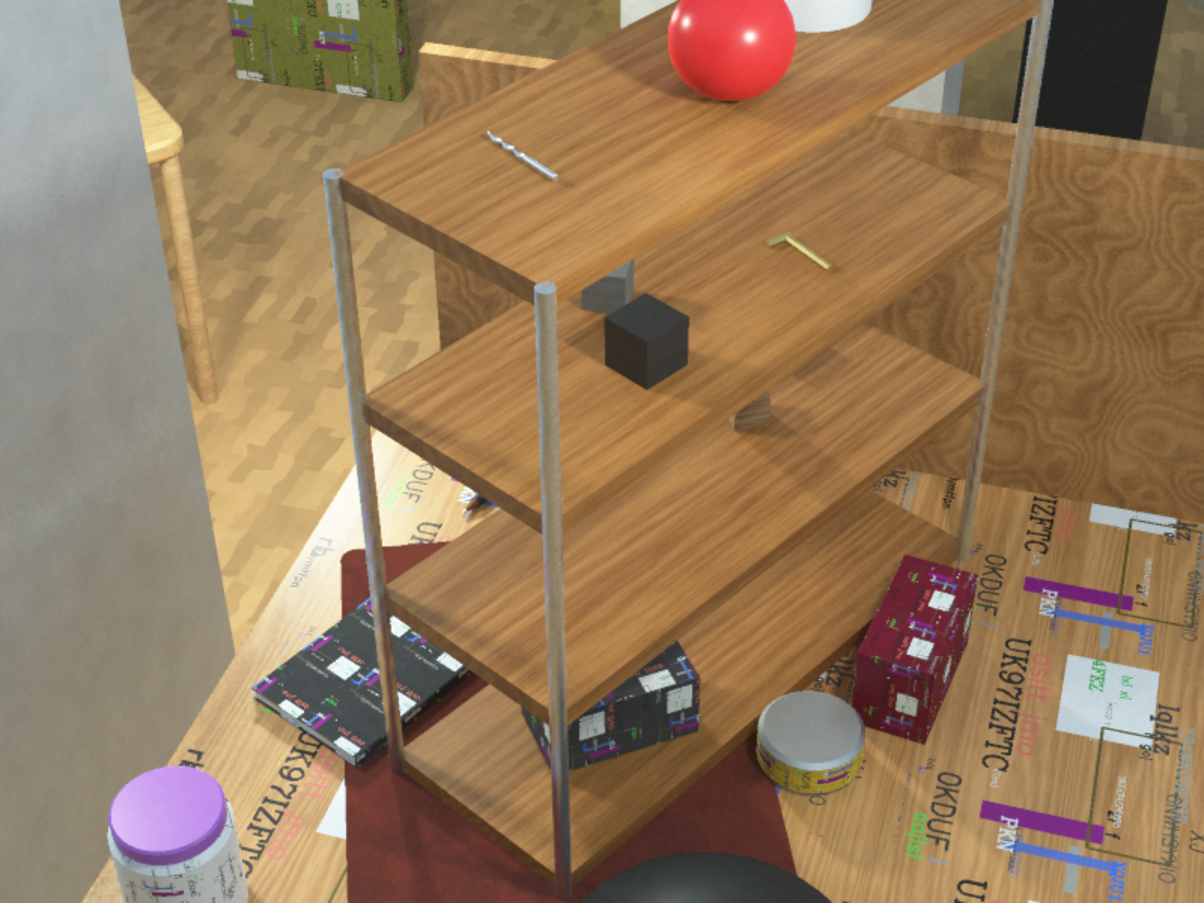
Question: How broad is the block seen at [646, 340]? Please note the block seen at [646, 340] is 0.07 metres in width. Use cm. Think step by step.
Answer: Physical size ≈ 7.0 cm (your figure)
Answer: 7.0 cm
